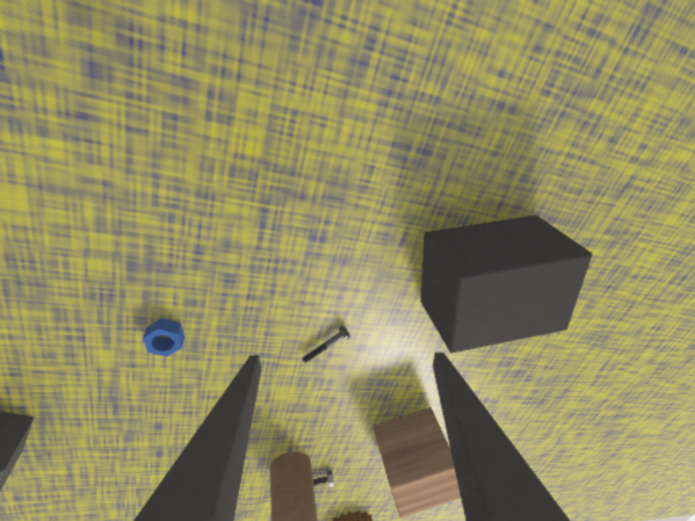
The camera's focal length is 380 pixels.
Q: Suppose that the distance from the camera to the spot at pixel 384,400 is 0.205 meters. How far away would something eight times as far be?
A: 1.64 meters
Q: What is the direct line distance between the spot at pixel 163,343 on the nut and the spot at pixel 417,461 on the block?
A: 0.135 meters
